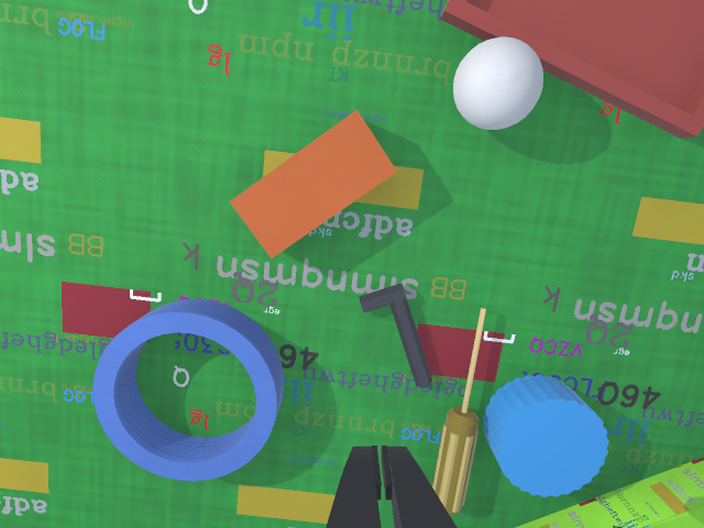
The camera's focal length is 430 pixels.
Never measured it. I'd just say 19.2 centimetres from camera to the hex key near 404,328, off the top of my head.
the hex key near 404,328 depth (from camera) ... 23.6 centimetres.
